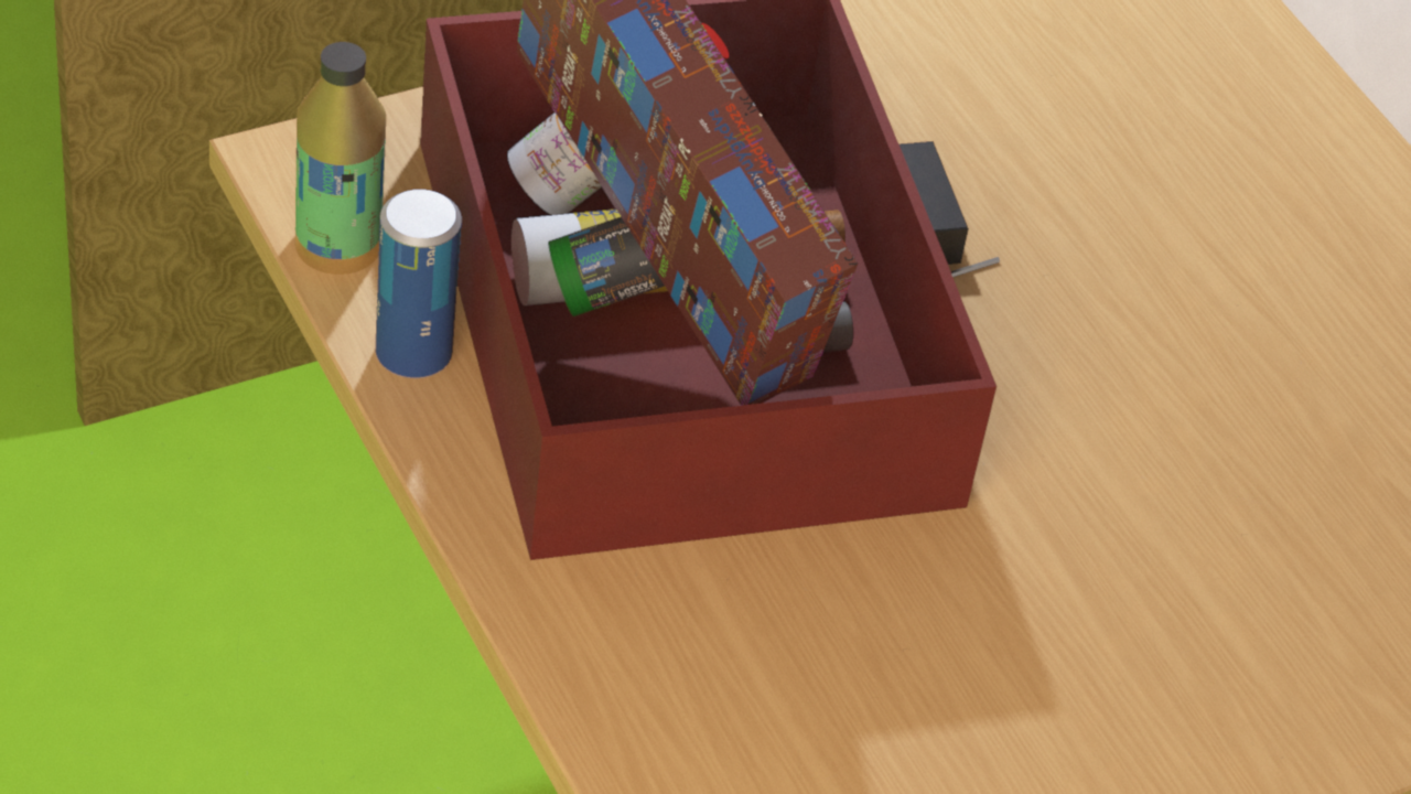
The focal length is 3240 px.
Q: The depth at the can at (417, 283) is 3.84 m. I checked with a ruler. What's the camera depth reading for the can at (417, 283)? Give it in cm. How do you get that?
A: Depth = 384.0 cm (given)
There's nothing to calculate: the depth is 384.0 cm.
